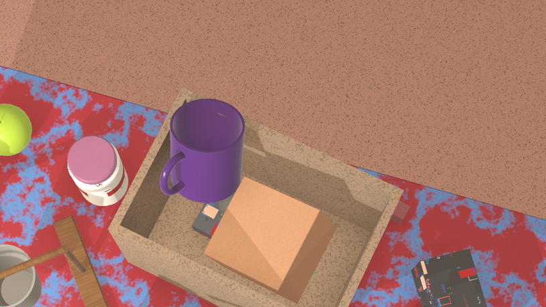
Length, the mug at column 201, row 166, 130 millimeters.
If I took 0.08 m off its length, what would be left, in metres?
0.05 m
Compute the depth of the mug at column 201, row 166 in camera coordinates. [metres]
1.25 m
